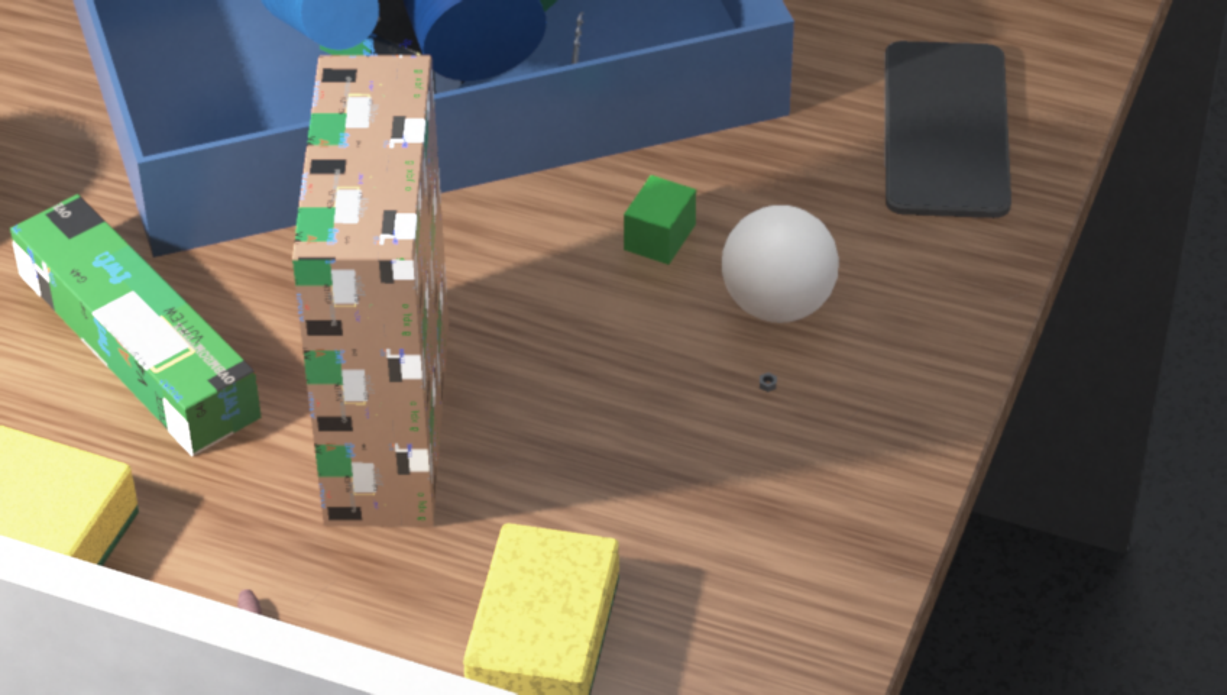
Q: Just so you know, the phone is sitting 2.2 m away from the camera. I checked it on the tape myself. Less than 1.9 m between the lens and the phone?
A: No
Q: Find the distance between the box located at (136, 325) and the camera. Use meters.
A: Approximately 2.01 m
